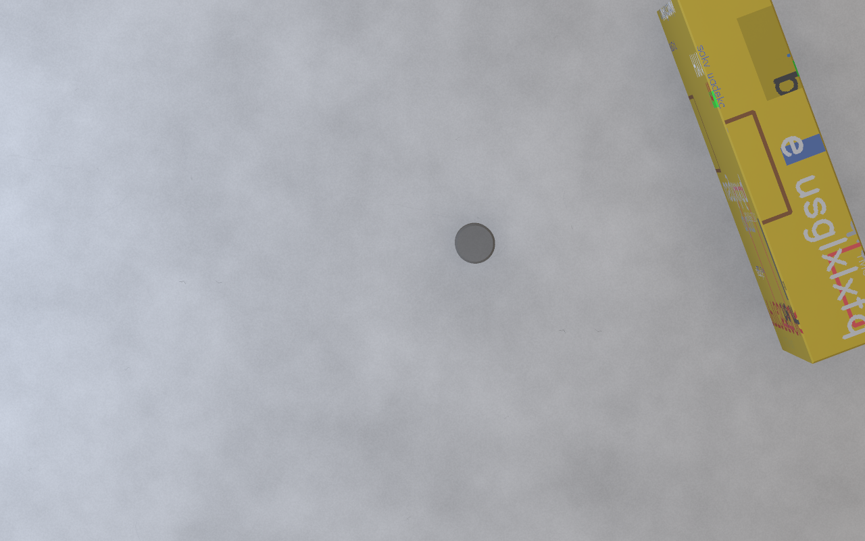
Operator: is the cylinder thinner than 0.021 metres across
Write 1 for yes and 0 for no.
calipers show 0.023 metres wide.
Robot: 0
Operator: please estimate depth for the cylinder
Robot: 1.396 metres
